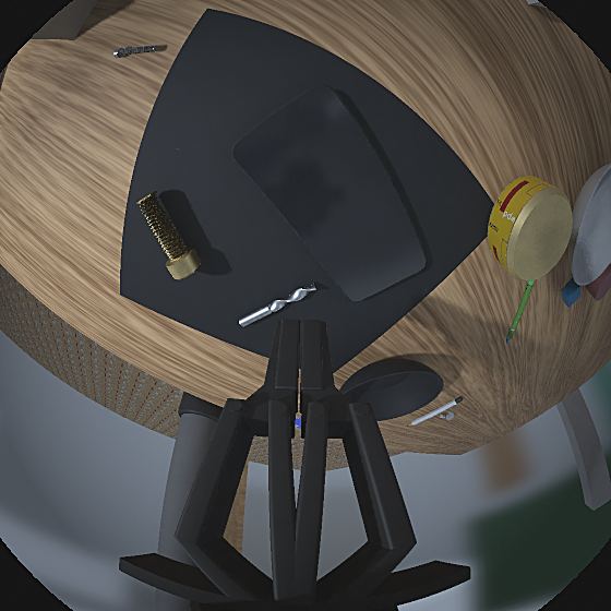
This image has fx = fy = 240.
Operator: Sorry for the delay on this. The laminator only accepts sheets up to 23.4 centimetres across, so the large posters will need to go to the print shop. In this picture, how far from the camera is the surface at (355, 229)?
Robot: Around 14.7 centimetres
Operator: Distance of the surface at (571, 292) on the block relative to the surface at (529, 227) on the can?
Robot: Around 19.8 centimetres
